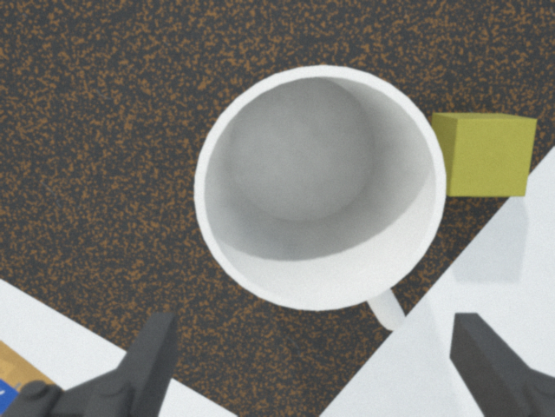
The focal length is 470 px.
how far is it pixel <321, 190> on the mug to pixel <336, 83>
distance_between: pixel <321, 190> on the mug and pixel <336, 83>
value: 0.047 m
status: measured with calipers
0.047 m.
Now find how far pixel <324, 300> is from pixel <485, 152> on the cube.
0.092 m.
